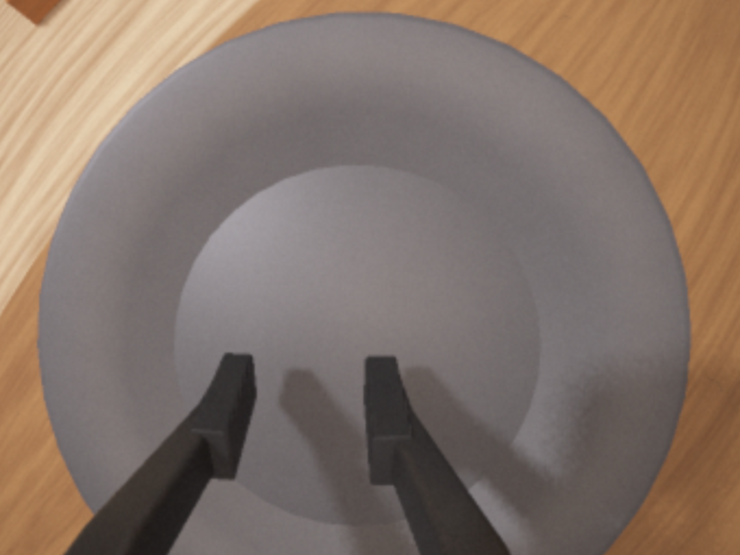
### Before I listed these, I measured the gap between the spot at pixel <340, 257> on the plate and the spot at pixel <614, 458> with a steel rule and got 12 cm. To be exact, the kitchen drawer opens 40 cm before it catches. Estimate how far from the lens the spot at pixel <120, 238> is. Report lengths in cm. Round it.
The depth is 15 cm.

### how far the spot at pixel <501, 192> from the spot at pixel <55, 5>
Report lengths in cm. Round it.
25 cm

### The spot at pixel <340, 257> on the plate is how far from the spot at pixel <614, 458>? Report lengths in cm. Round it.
It comes to 12 cm.

